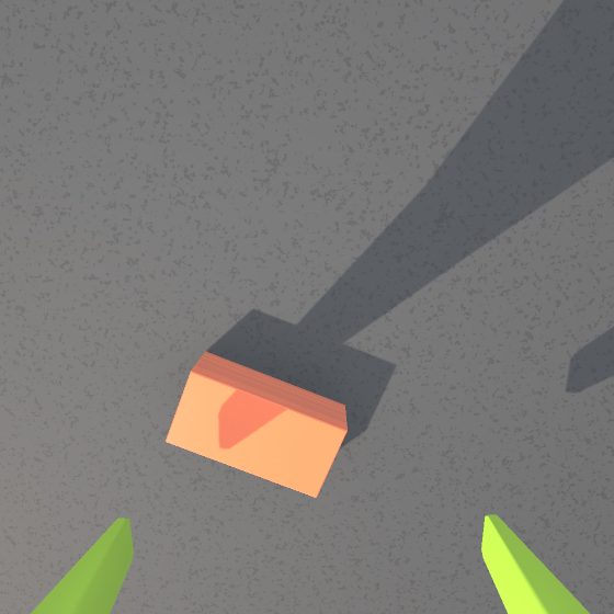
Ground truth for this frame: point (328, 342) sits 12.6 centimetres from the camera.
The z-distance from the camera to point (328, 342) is 12.6 centimetres.
